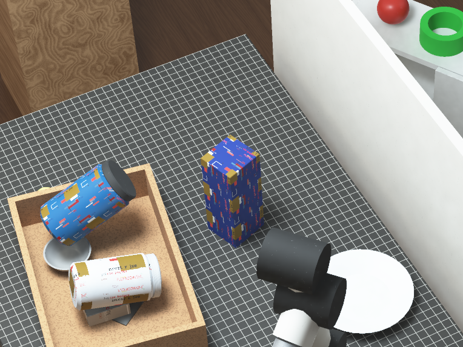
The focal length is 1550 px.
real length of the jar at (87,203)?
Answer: 0.17 metres
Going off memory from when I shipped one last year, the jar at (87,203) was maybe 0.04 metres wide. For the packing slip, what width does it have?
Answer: 0.09 metres
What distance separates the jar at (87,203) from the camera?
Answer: 2.66 metres
